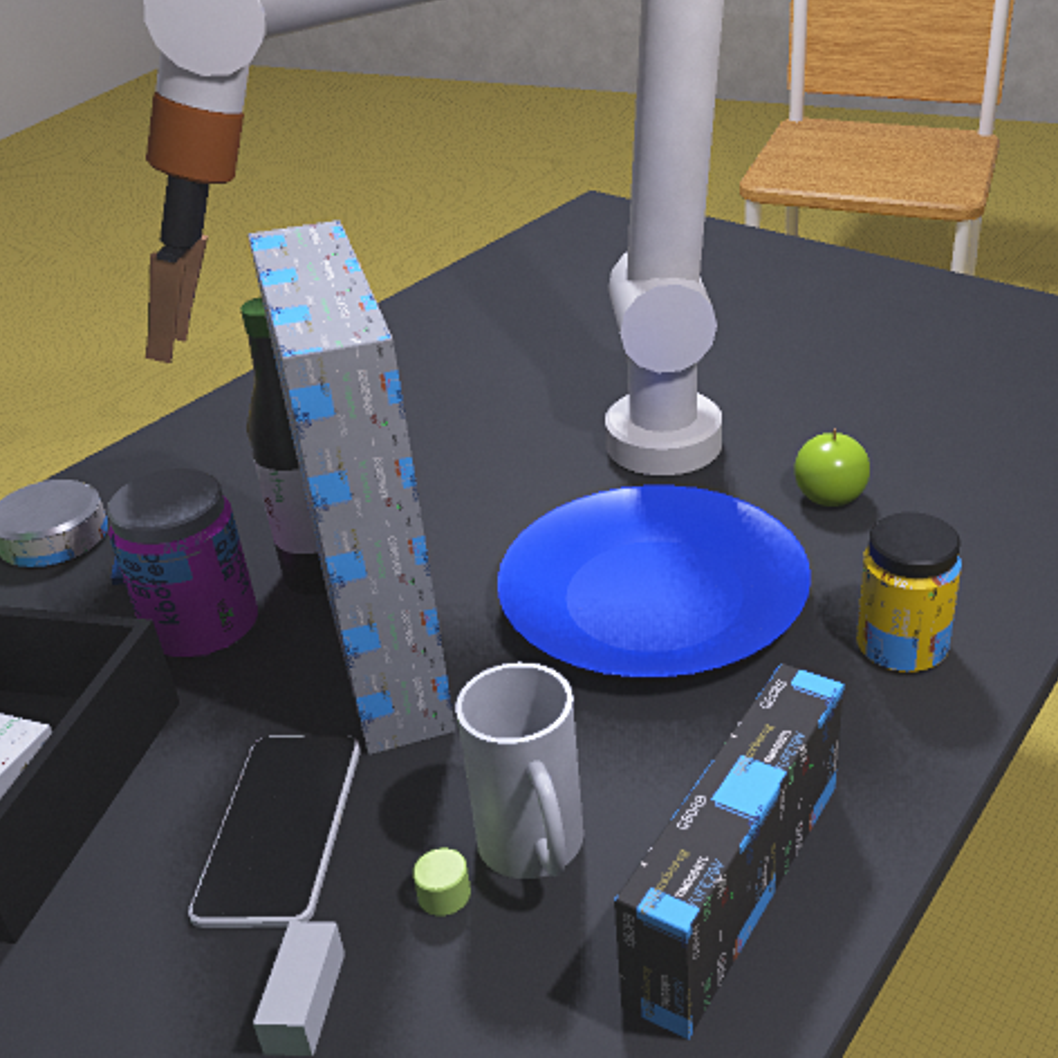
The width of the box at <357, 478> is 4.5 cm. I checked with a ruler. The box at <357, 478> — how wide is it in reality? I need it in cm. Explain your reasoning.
Real size = 4.5 cm, as given
Answer: 4.5 cm
